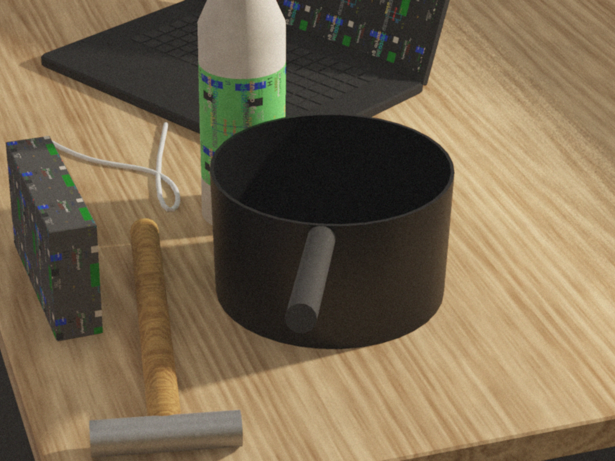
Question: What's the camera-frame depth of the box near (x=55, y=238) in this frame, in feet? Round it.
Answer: 4

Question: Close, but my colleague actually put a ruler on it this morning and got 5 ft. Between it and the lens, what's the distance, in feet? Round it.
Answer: 5

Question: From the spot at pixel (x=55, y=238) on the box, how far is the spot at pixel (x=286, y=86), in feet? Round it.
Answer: 2

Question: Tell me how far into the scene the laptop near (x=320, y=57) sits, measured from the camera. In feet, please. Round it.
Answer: 7

